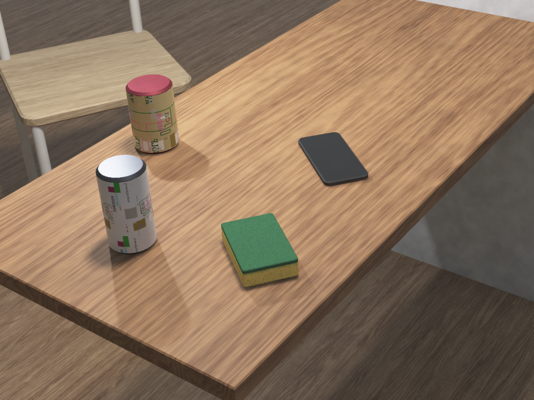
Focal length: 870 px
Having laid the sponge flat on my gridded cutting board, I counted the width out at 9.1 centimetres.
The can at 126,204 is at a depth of 129.7 centimetres.
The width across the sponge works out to 9.1 centimetres.
